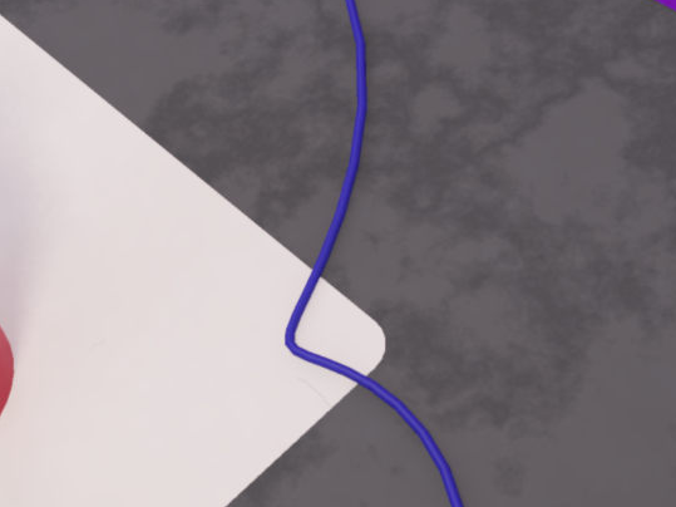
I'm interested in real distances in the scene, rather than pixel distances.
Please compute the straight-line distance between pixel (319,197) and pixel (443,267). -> My estimate is 4.8 cm.
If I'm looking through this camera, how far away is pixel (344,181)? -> About 49.4 cm.
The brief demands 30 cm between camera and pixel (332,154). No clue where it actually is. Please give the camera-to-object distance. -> 50.3 cm or so.
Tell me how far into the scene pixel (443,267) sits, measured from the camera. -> Roughly 47.4 cm.
